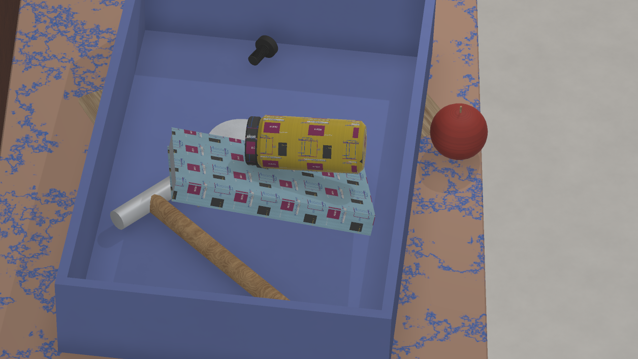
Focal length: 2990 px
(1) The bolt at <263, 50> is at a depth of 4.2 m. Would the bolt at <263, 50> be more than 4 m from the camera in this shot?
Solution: Yep
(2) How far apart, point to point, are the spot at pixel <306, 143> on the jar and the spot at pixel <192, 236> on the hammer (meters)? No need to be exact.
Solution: 0.2 m
